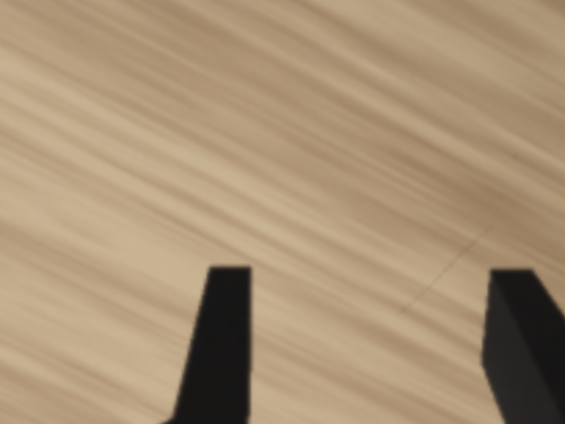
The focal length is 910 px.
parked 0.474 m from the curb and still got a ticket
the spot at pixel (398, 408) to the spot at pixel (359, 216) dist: 0.087 m
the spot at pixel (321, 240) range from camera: 0.346 m
